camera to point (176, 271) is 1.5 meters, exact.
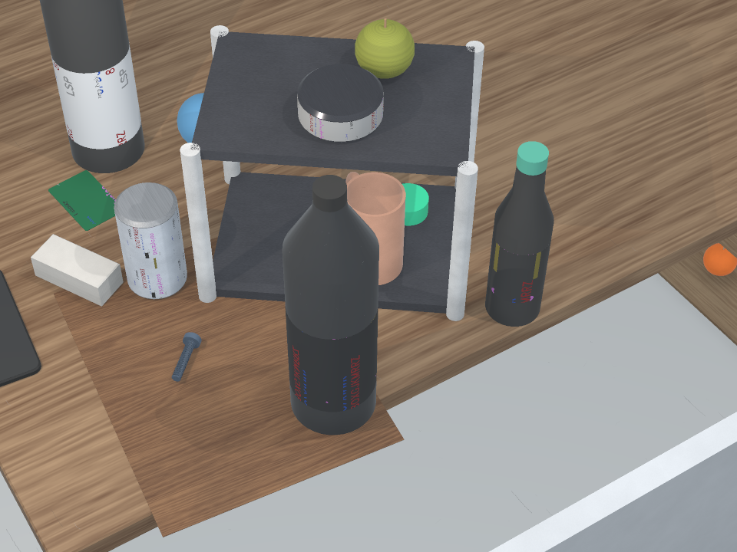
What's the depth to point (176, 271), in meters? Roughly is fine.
1.5 meters
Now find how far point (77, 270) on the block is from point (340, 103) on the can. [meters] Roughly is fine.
0.4 meters
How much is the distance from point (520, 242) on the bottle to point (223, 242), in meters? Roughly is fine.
0.4 meters
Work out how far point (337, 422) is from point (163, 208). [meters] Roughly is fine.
0.3 meters
